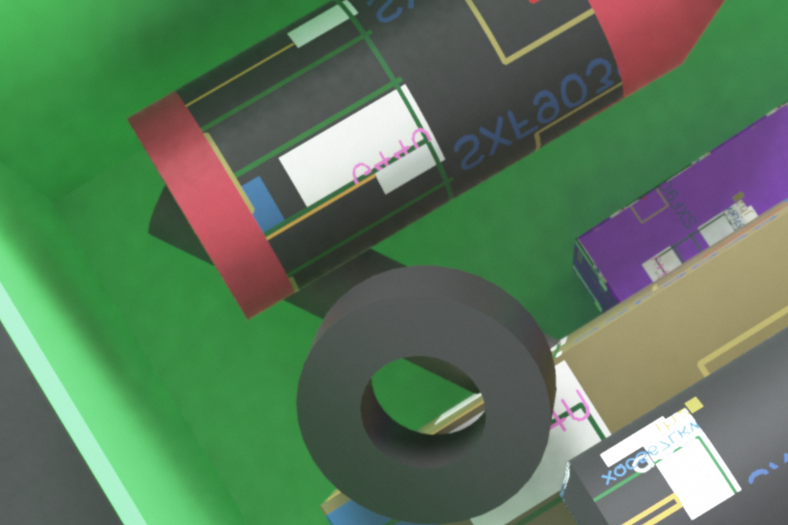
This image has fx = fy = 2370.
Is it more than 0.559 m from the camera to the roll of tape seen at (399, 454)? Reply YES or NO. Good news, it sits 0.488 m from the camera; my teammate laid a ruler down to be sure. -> NO
